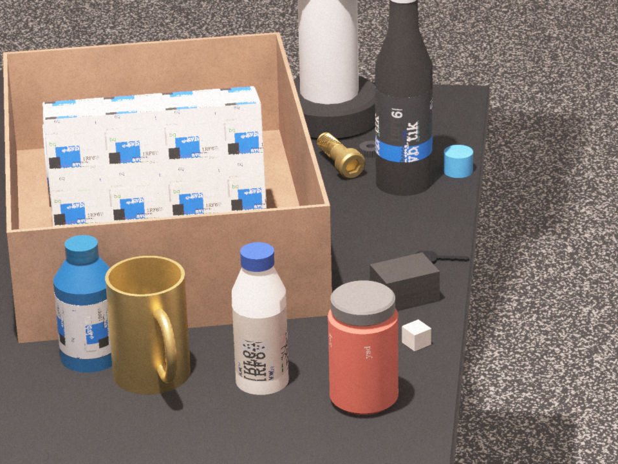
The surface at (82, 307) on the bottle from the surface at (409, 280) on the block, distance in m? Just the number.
0.32
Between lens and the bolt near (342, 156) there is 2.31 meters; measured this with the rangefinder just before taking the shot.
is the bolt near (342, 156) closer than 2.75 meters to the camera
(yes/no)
Yes
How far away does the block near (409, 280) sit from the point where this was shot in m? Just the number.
2.07
